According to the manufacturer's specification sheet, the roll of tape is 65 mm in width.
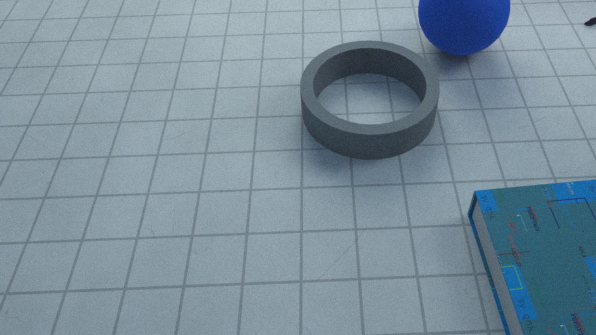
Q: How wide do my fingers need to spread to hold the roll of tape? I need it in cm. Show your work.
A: Physical size ~ 6.5 cm (given)
There's nothing to calculate: the width is 6.5 cm.
